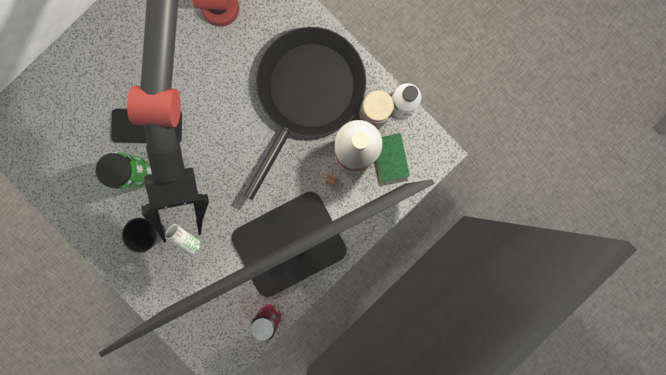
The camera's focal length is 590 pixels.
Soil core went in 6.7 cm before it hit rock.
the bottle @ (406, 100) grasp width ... 5.3 cm
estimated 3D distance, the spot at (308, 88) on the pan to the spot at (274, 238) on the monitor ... 34.3 cm
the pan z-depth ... 132.5 cm
